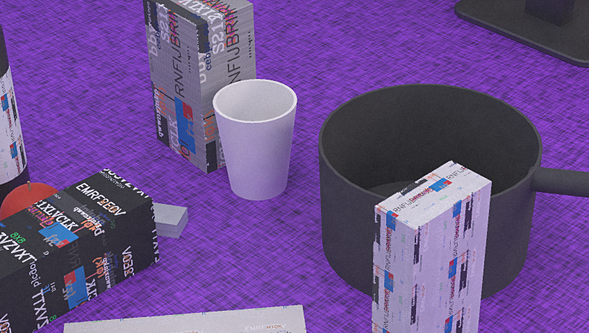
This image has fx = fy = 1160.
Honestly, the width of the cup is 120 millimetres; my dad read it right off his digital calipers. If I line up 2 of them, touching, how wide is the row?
240 millimetres.
